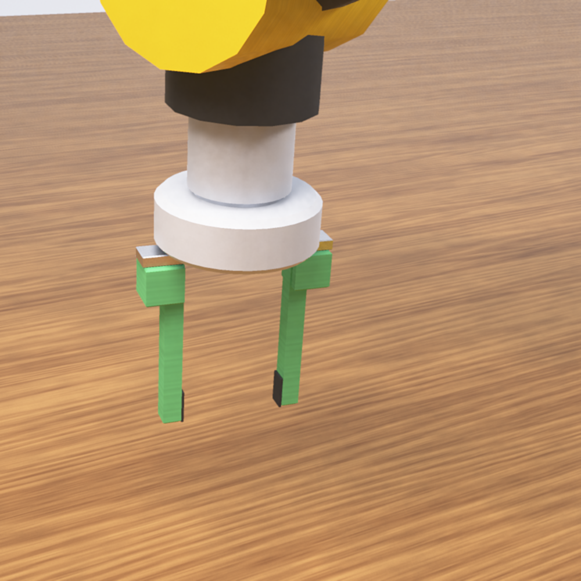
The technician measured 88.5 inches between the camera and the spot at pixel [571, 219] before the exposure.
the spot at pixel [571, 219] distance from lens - 88.5 inches
